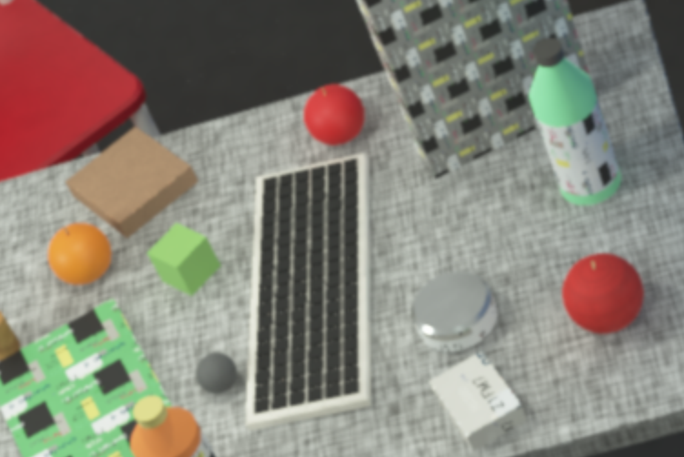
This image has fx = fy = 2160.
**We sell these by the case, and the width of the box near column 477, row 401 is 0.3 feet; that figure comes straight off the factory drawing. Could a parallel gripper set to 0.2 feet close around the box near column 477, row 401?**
no

